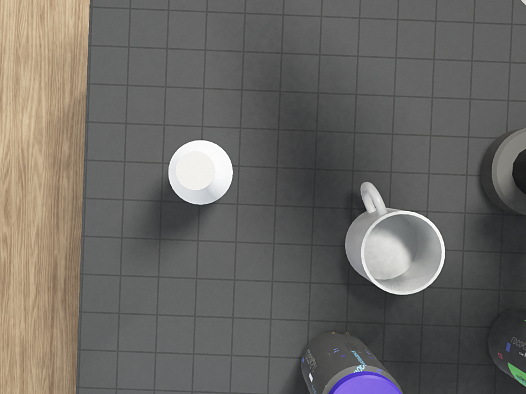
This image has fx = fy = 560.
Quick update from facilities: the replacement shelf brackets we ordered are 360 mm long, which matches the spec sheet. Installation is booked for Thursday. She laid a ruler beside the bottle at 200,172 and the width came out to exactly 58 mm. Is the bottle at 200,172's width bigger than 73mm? No.
